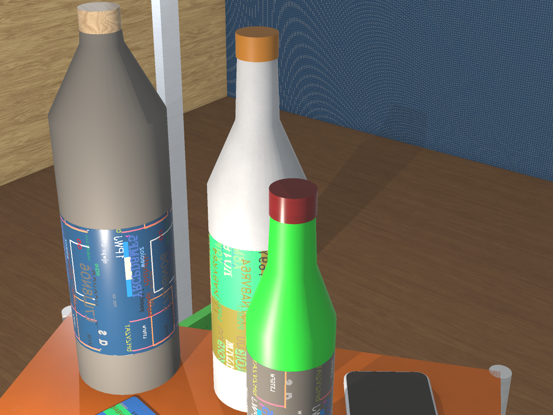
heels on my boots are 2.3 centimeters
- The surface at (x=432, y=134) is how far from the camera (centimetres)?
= 428.9
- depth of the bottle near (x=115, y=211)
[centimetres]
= 61.5
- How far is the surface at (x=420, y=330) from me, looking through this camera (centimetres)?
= 286.9
